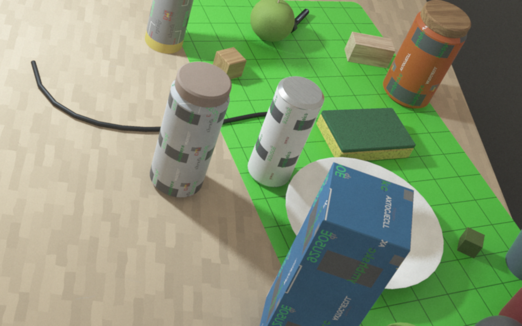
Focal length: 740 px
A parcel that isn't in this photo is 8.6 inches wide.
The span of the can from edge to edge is 2 inches.
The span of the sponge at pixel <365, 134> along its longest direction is 4.6 inches.
